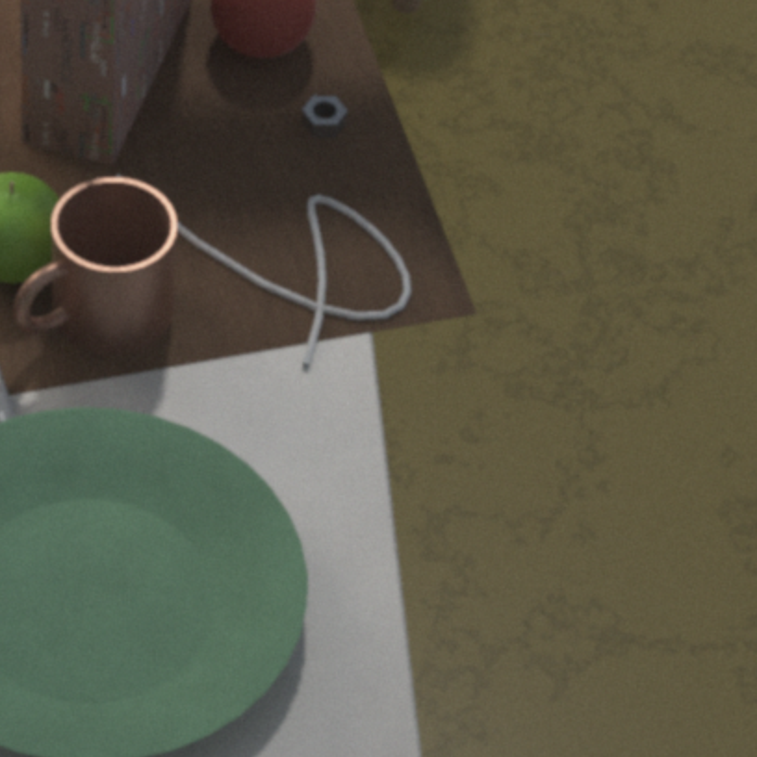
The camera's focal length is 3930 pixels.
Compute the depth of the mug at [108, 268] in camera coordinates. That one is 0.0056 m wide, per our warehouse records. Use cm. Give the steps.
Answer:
0.0056 m can't be right, so I'll go by the picture.
Real size: about 8.1 cm
Endpoints: (53, 248), (173, 284)
Size in the image = sqrt((173 - 53)^2 + (284 - 248)^2) = 125 px
Depth = focal length * real size / size in the image = 3930 * 8.1 / 125 = 254.7 cm
